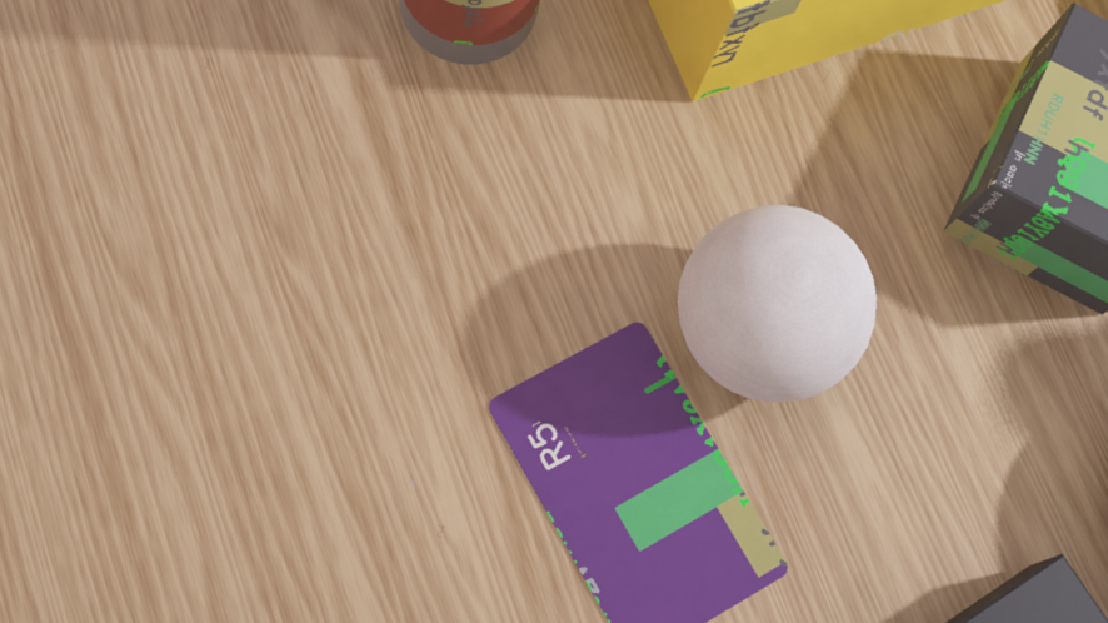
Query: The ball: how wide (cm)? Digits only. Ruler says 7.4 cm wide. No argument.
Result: 7.4
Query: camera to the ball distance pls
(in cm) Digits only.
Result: 63.4
